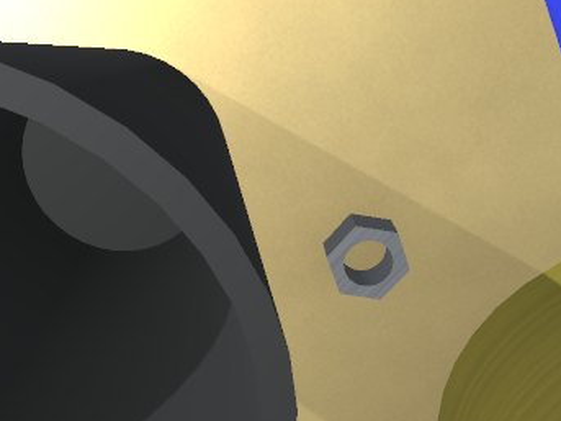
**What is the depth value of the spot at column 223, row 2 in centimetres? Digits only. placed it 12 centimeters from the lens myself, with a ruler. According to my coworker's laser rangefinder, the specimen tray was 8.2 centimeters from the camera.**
12

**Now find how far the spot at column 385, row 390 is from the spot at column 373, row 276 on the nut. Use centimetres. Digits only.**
3.1

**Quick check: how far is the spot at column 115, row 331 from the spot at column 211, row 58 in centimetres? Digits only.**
5.2

